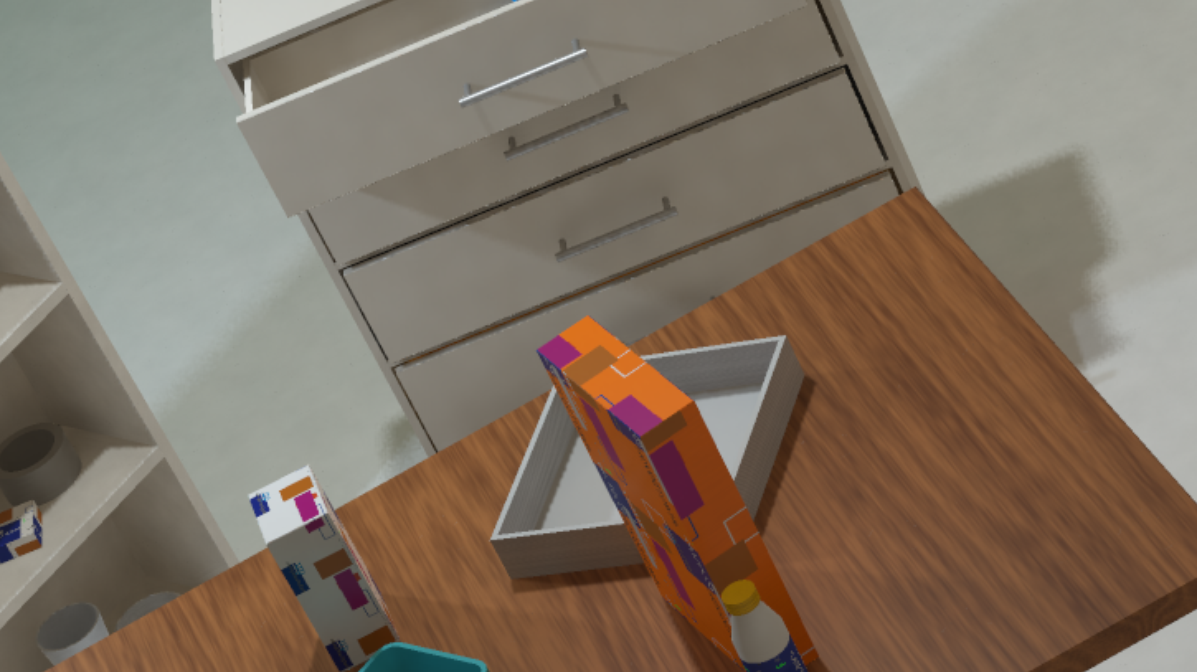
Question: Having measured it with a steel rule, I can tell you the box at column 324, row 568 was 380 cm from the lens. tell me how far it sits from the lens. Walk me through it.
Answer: Depth ≈ 380.0 cm (given)
Answer: 380.0 cm
